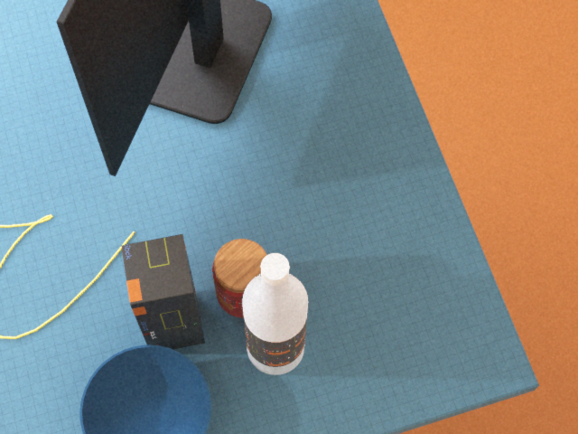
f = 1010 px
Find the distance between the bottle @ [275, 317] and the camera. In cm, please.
I'd estimate 113.5 centimetres.
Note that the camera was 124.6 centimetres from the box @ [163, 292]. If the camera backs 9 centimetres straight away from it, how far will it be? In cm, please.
That would be 133.6 centimetres.
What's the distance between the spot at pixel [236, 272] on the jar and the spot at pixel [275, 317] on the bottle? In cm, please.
Straight line: 15.6 centimetres.
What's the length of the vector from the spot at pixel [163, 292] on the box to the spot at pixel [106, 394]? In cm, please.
It comes to 23.3 centimetres.
